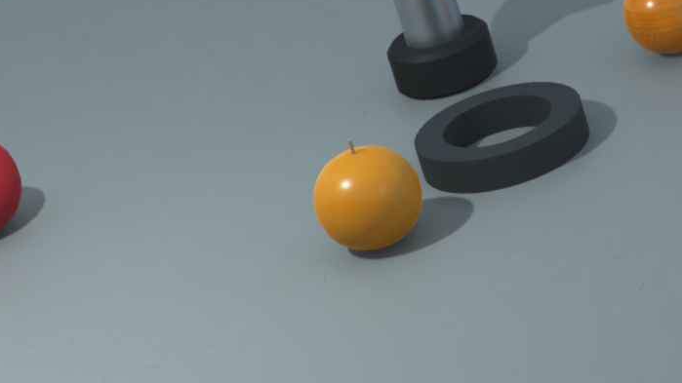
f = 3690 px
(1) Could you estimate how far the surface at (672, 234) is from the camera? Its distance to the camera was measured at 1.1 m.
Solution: 1.1 m.
